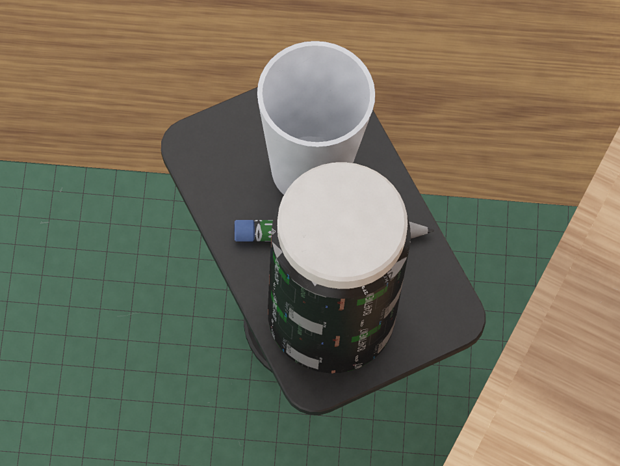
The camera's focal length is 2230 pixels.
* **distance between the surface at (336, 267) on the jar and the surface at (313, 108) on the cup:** 195 mm
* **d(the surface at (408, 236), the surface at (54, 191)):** 412 mm
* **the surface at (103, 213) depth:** 1619 mm
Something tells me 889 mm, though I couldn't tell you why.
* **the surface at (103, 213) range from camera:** 1619 mm
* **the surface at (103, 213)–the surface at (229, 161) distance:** 192 mm
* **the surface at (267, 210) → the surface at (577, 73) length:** 1031 mm
